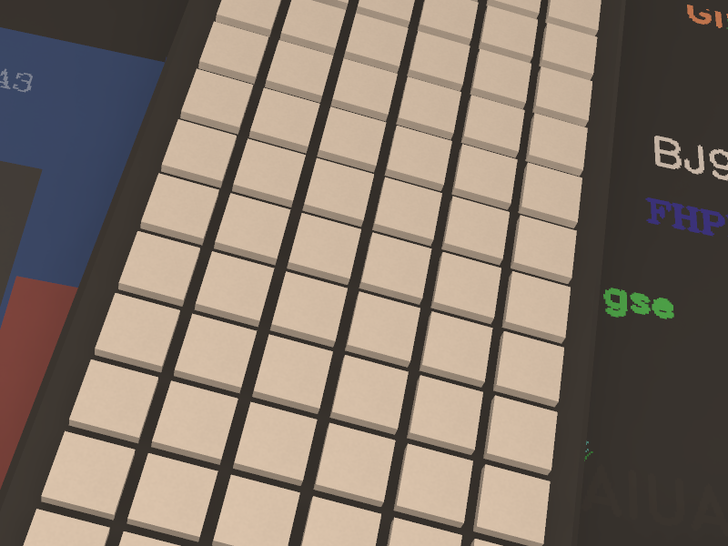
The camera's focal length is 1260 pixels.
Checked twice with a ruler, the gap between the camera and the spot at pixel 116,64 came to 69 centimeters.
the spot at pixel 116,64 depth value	69 centimeters
